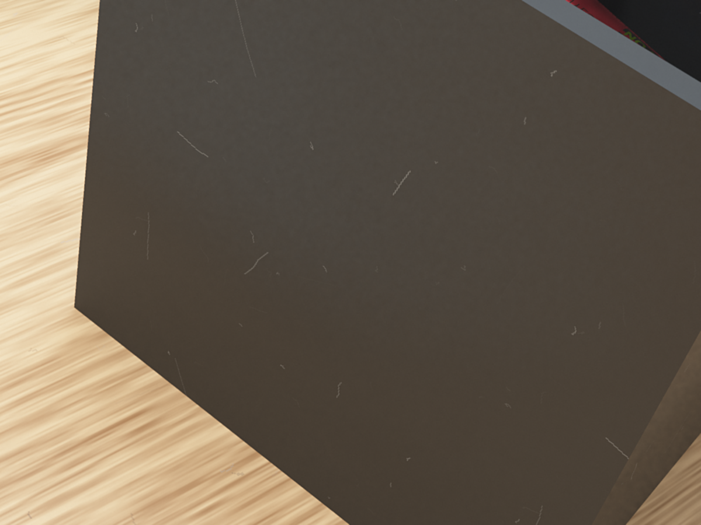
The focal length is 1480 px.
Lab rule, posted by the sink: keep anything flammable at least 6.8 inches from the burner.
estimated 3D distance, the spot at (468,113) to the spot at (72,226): 9.5 inches
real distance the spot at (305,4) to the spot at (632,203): 4 inches
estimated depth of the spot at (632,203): 13.8 inches
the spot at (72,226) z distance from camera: 22.3 inches
